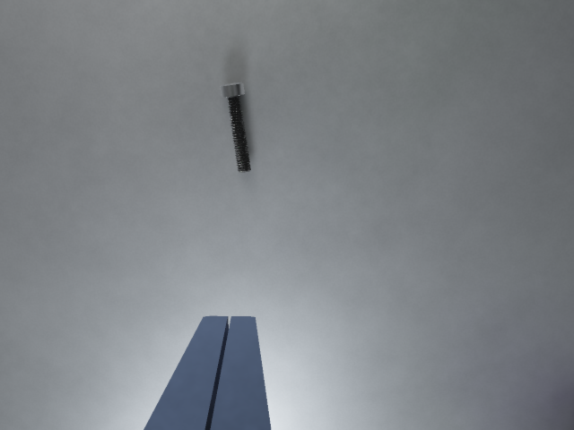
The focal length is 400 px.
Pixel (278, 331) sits 20 centimeters from the camera.
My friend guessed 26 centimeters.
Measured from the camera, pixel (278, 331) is 20 centimeters away.
